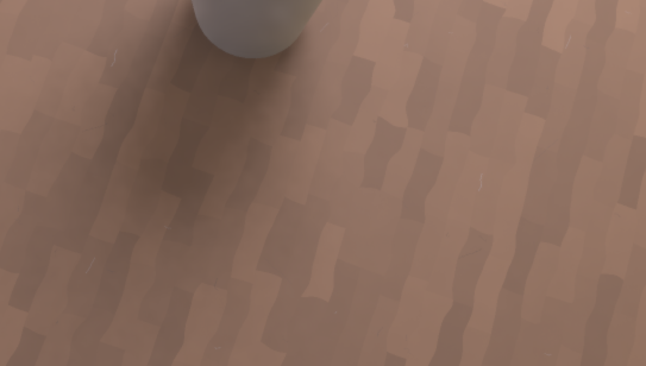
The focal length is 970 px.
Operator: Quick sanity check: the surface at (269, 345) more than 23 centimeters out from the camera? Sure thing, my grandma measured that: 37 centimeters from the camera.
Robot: yes
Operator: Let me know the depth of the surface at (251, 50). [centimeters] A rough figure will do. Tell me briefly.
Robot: It's 39 centimeters away.
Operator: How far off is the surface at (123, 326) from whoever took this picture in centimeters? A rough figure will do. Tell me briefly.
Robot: Depth: 36 centimeters.
